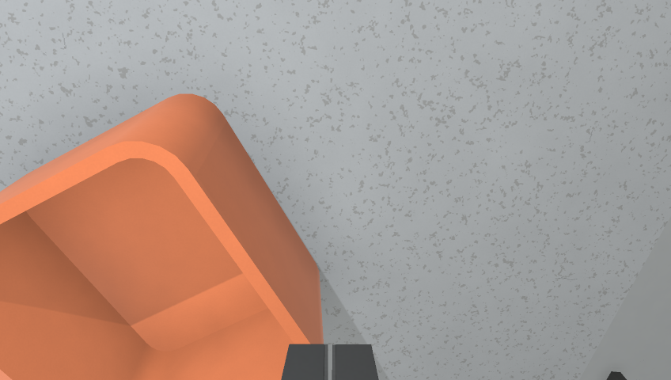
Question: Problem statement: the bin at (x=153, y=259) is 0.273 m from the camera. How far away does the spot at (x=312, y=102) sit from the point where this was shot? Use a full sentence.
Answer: The spot at (x=312, y=102) has a depth from the camera of 0.243 m.

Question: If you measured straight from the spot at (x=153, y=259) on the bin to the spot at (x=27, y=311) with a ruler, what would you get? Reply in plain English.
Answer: Straight-line distance, the spot at (x=153, y=259) on the bin to the spot at (x=27, y=311): 0.068 m.

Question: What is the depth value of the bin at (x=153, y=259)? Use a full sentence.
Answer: Seen from the camera, the bin at (x=153, y=259) lies at a depth of 0.273 m.

